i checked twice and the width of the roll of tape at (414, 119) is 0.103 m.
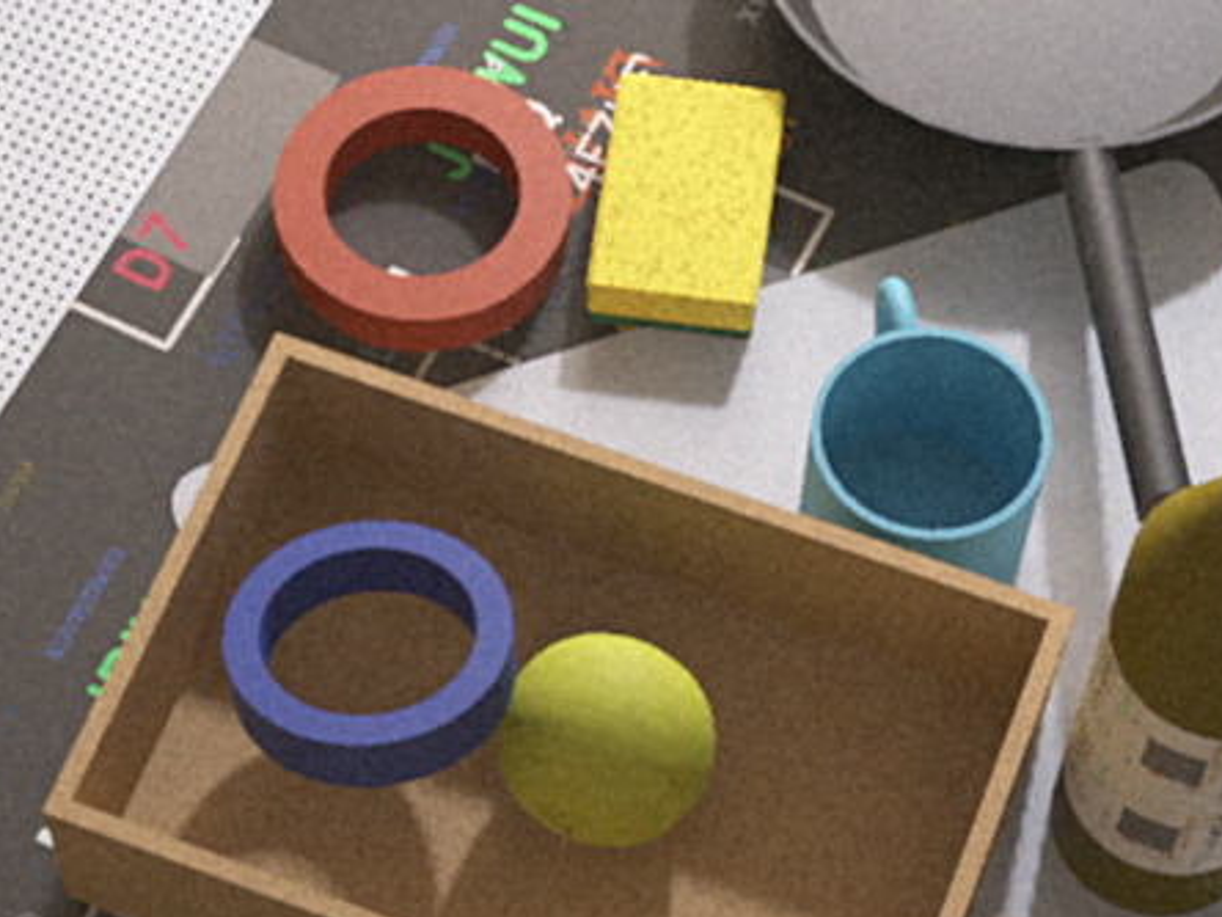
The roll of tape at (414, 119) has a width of 0.103 m.
